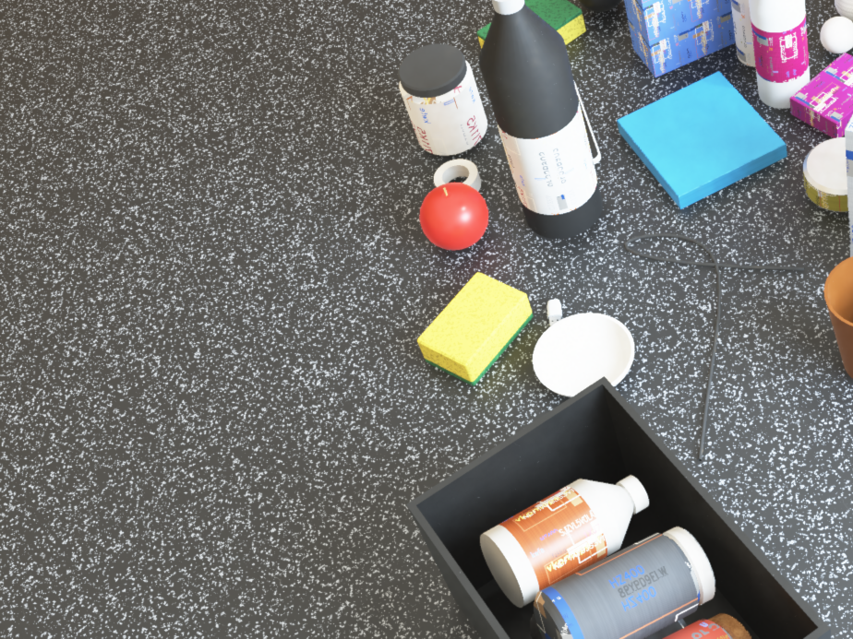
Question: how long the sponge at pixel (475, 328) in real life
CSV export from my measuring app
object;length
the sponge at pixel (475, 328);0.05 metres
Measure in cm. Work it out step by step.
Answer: True size ≈ 5.0 cm (as stated)
Answer: 5.0 cm
